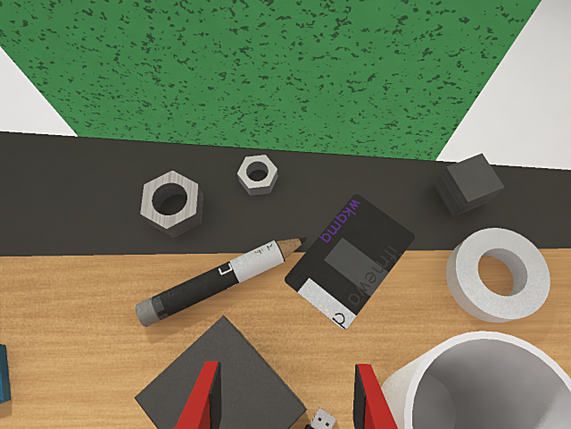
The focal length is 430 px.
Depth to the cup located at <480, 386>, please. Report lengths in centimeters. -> 23 centimeters.
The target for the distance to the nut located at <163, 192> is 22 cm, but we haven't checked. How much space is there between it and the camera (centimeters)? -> 31.3 centimeters.
